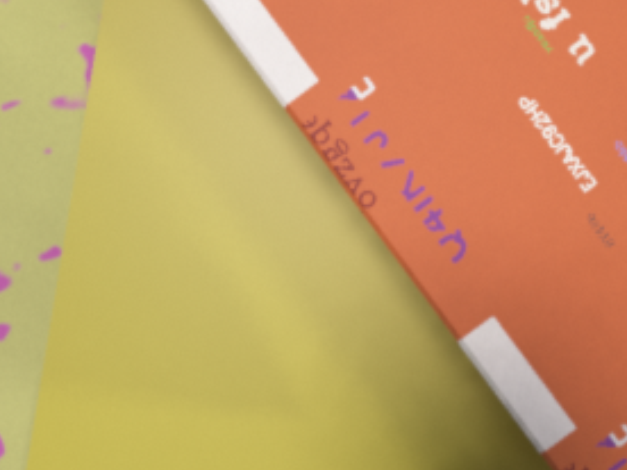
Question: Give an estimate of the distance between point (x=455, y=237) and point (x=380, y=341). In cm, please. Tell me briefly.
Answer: Somewhere around 3.7 cm.

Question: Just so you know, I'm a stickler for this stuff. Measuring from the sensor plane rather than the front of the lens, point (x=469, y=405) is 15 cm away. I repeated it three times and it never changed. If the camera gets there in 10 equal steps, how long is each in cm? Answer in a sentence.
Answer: Going by the figure you gave, it's 1.5 cm.

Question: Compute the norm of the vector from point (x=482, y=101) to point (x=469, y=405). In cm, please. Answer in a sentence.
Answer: It comes to 5.8 cm.

